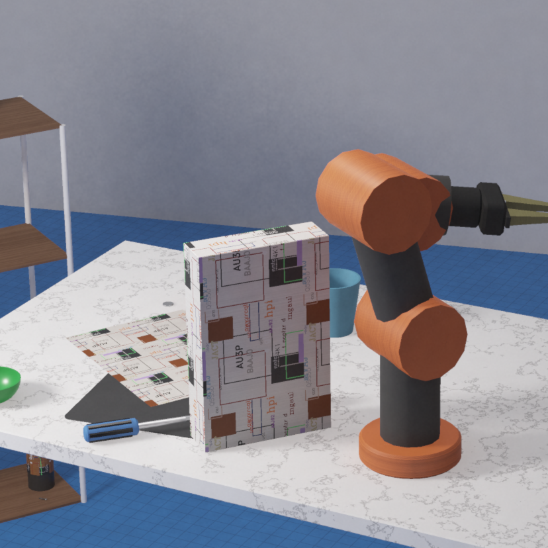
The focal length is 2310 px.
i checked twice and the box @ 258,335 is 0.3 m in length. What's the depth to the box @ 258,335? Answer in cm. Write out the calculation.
Real span ≈ 30.0 cm, as given
Opposite edges: (255, 231), (263, 440)
Span in pixels = √((263 − 255)² + (440 − 231)²) = 209 px
Depth = focal length × real span ÷ span in pixels = 2310 × 30.0 ÷ 209 = 331.6 cm
